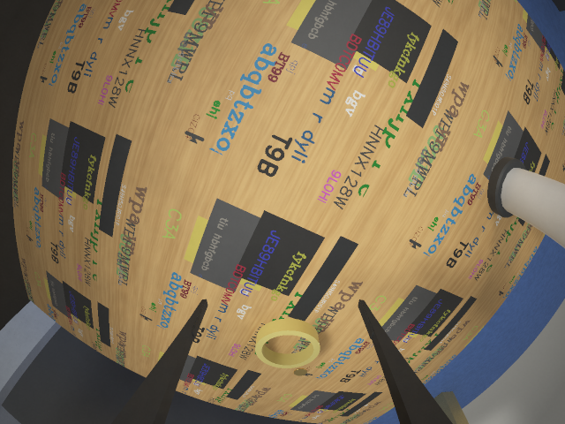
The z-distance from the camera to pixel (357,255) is 28.5 cm.
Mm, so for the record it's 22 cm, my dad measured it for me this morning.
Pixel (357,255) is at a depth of 22 cm.
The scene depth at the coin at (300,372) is 28.1 cm.
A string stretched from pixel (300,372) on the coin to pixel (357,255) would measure 19.4 cm.
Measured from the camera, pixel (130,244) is 21.6 cm away.
